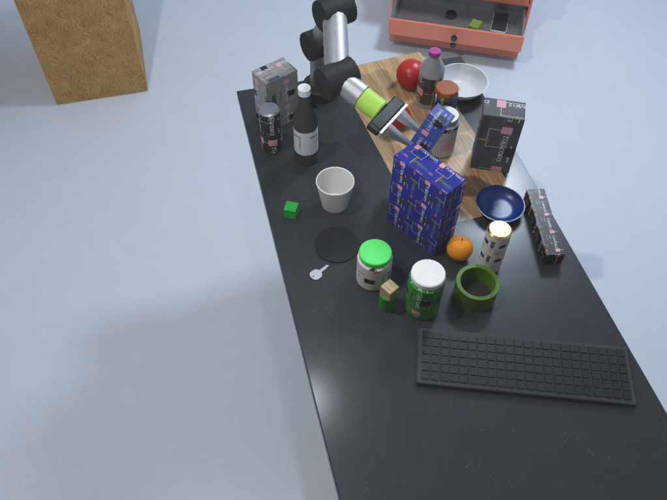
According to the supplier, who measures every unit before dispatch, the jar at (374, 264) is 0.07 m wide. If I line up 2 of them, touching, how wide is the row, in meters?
Going by the figure you gave, it's 0.14 m.

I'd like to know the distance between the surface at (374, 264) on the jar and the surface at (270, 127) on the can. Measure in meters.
The surface at (374, 264) on the jar and the surface at (270, 127) on the can are 0.47 m apart.

